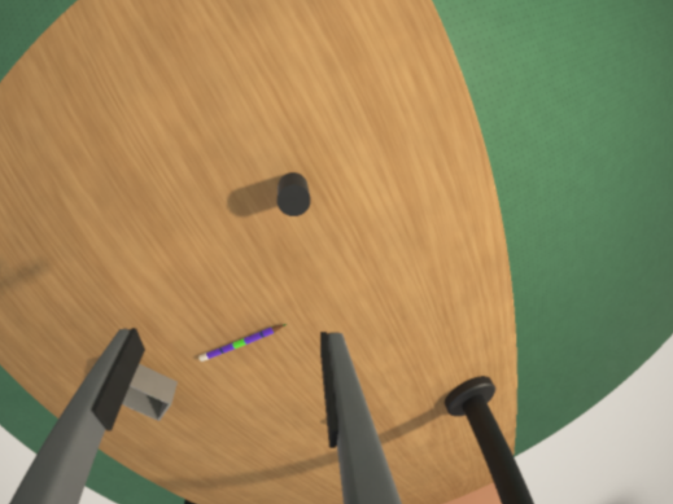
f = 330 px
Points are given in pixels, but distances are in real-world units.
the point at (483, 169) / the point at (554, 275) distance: 185.1 centimeters.
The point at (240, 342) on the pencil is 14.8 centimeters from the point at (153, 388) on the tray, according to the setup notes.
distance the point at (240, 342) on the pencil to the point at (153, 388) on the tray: 14.8 centimeters.
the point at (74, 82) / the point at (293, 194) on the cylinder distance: 23.6 centimeters.
